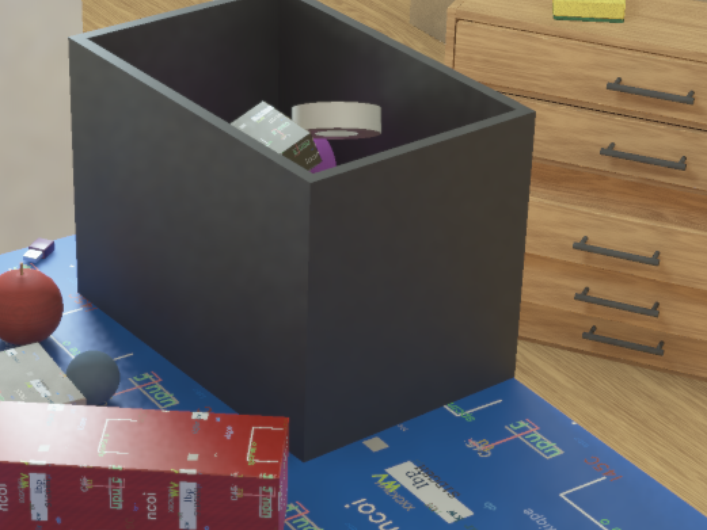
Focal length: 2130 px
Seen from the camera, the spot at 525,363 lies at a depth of 3.4 m.
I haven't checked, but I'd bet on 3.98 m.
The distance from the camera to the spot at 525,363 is 3.4 m.
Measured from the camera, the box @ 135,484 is 1.36 m away.
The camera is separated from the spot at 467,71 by 3.27 m.
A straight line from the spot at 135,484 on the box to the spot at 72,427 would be 0.07 m long.
